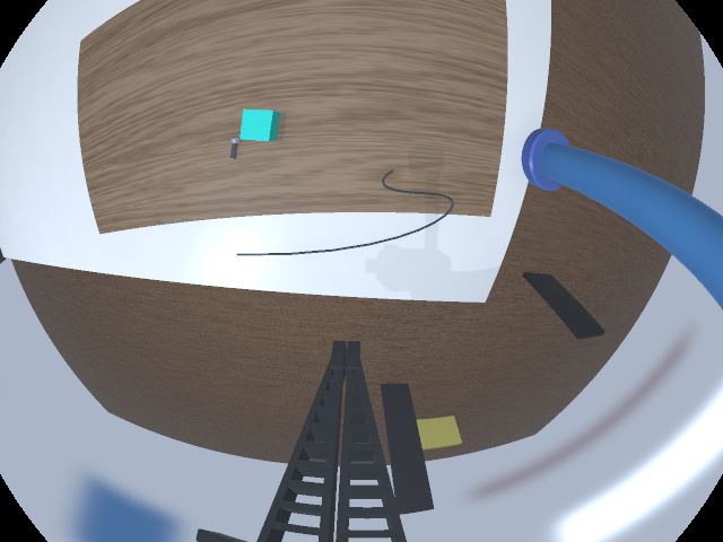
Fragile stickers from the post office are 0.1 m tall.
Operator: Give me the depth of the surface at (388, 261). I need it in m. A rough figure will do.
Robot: 0.36
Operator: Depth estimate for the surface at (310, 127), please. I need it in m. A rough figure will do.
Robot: 0.26
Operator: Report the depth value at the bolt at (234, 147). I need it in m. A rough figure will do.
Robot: 0.25
